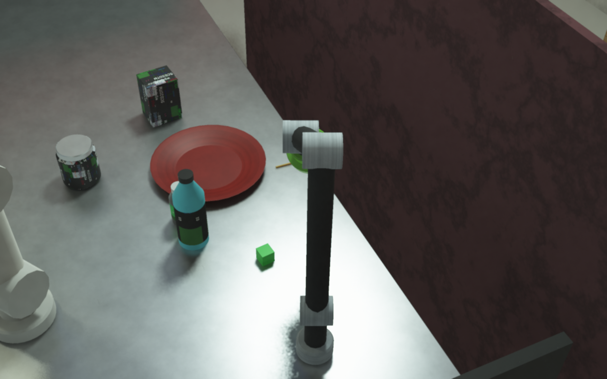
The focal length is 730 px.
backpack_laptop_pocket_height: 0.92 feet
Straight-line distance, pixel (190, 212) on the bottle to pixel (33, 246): 1.2 feet.
